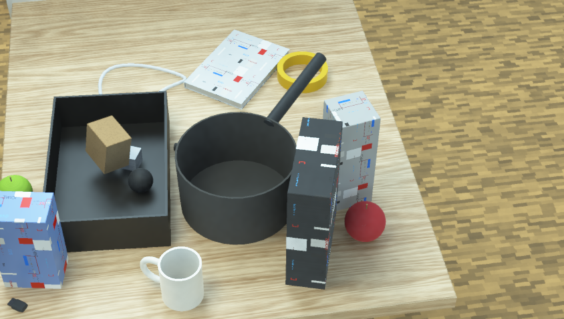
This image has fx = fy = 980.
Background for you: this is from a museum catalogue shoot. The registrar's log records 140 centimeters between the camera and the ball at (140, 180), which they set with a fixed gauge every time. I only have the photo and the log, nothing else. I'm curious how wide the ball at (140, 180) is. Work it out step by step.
Depth ≈ 140.0 cm (your figure)
Edge pixels: (131, 171), (149, 189)
Size in the image = √((149 − 131)² + (189 − 171)²) = 25 px
Physical size = depth × size in the image / focal length = 140.0 × 25 / 980 = 3.6 cm
